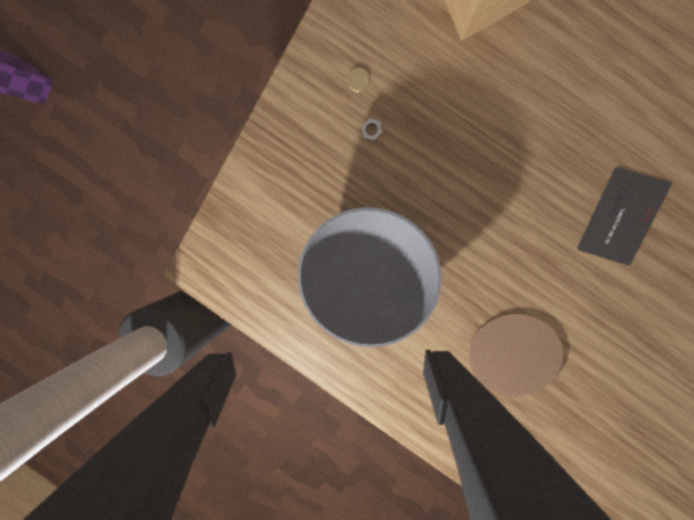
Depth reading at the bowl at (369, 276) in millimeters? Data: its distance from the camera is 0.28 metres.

280 millimetres

